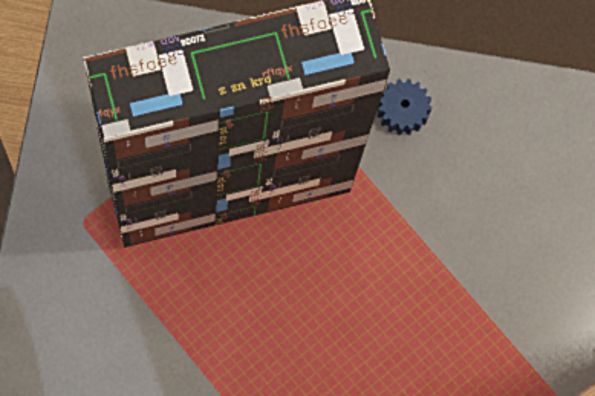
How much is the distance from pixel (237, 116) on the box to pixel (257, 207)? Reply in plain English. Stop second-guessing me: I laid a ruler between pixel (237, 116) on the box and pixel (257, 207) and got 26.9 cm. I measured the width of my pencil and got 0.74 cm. Measured point to point, pixel (237, 116) on the box and pixel (257, 207) are 26.9 cm apart.
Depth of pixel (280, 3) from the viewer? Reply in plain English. Pixel (280, 3) has a depth from the camera of 200.8 cm.
